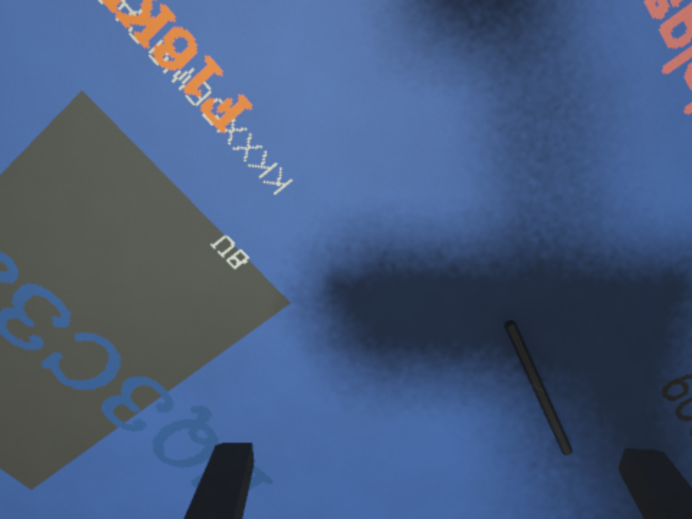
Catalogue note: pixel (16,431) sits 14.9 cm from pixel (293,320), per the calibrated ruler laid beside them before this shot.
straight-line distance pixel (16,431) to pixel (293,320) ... 14.9 cm
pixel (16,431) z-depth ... 25.7 cm
